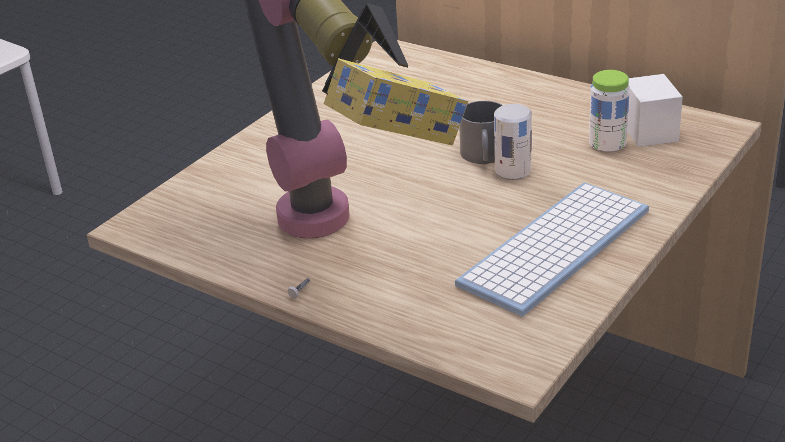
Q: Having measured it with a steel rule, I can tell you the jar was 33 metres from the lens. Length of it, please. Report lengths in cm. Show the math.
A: 33 metres can't be right, so I'll go by the picture.
Depth ≈ 209.2 cm
Opposite edges: (607, 152), (610, 69)
Span in pixels = √((610 − 607)² + (152 − 69)²) = 83 px
Focal length ≈ 1160 px
True span = depth × span in pixels ÷ focal length = 209.2 × 83 ÷ 1160 = 15.0 cm
